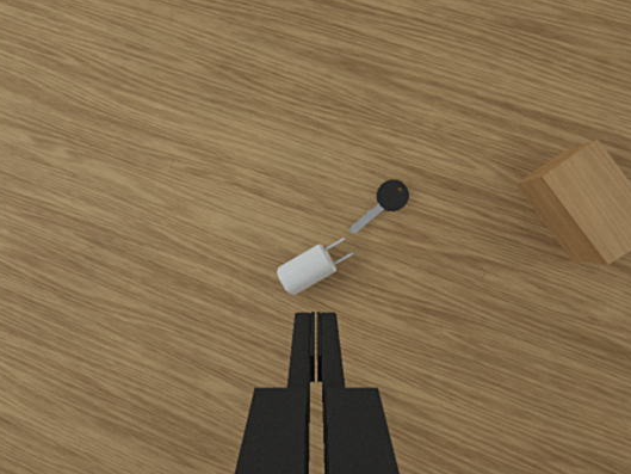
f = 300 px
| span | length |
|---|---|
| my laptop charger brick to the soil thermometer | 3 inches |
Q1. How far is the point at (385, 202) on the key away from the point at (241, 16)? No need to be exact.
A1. 7 inches or so.

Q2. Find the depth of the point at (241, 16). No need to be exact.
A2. It's about 10 inches away.

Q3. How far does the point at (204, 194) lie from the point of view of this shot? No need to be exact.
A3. Around 10 inches.

